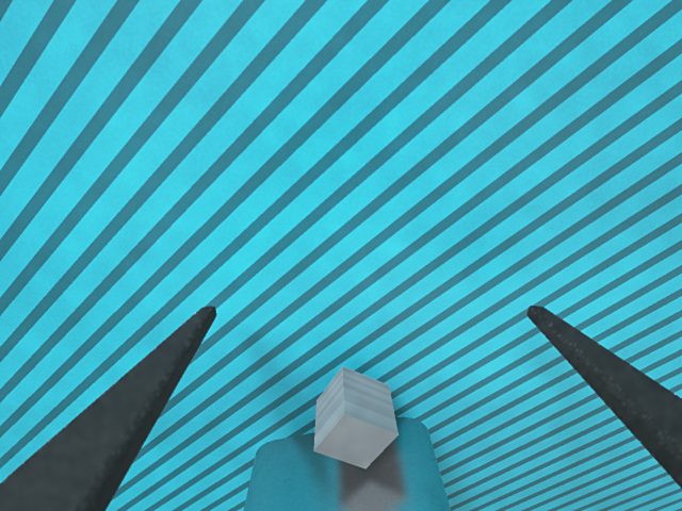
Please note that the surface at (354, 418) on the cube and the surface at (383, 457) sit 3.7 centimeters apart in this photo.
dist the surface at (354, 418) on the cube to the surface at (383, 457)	3.7 centimeters.
